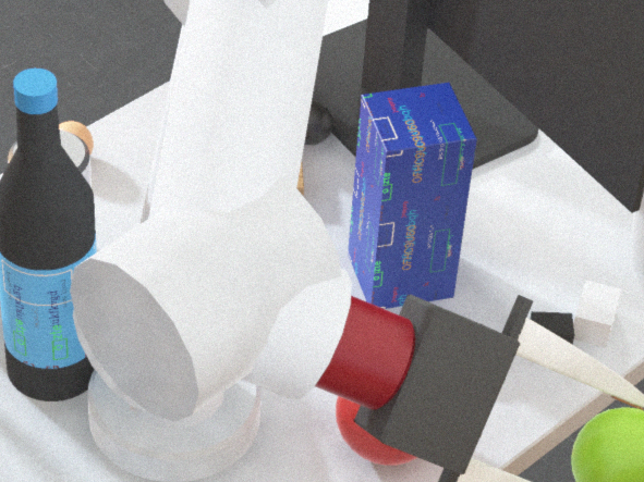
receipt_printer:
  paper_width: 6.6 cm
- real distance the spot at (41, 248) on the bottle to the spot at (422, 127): 31.6 cm
